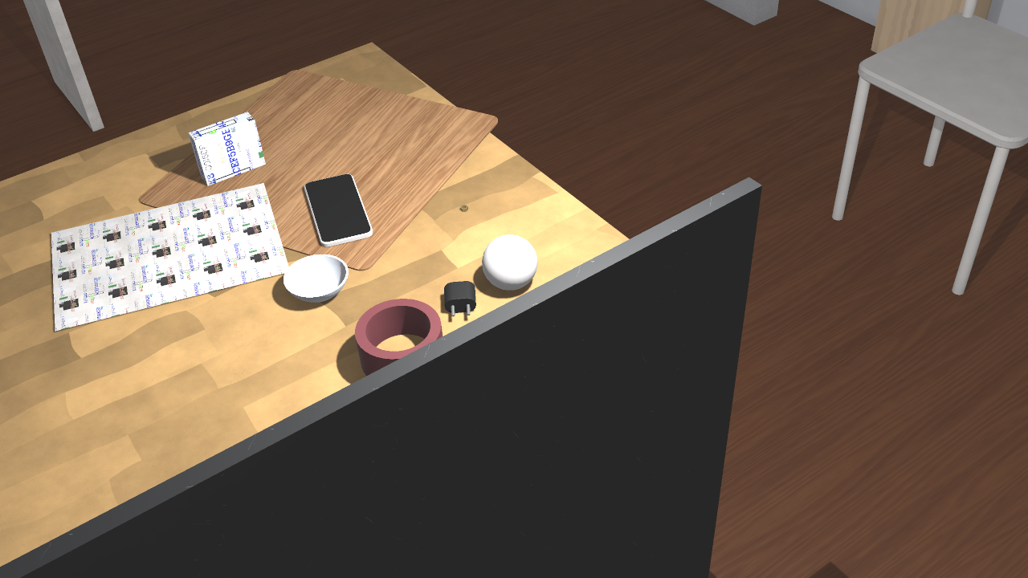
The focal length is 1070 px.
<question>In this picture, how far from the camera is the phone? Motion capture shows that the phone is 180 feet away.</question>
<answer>Roughly 4.9 feet. The 180 feet figure must have the wrong number or unit.</answer>
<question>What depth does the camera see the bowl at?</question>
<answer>4.5 feet</answer>
